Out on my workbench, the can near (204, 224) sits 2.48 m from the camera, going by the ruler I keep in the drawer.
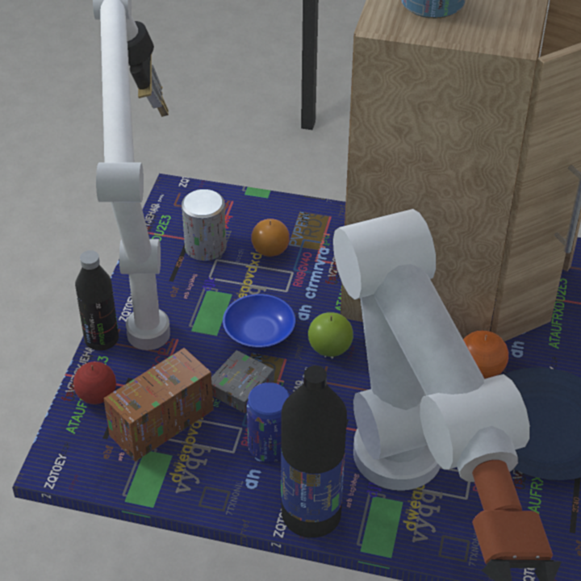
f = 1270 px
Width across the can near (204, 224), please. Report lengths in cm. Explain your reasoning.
Distance = 248.0 cm (as stated)
Opposite edges: (183, 226), (224, 224)
Size in pixels = sqrt((224 - 183)**2 + (226 - 224)**2) = 41 px
True size = distance * size in pixels / focal length = 248.0 * 41 / 1270 = 8.0 cm
